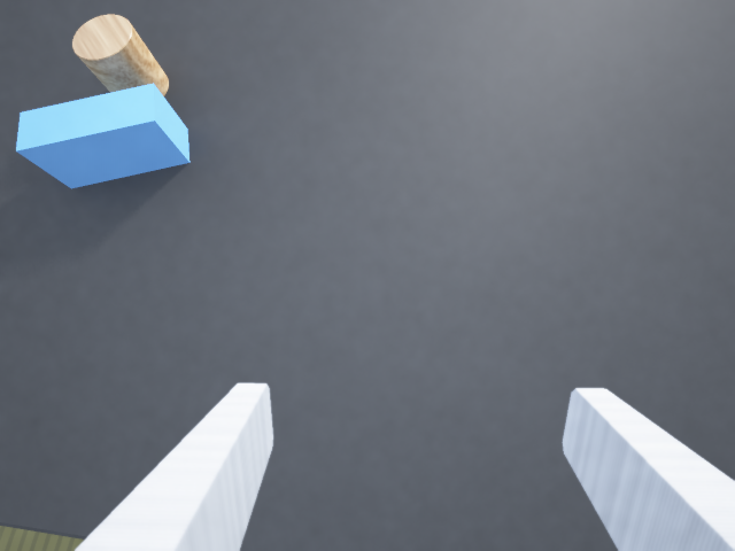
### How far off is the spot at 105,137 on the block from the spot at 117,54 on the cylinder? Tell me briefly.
Close to 5.3 cm.

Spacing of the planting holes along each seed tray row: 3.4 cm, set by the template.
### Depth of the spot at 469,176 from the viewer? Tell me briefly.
22.3 cm or so.

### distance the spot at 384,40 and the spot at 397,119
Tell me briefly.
Roughly 6.6 cm in a straight line.

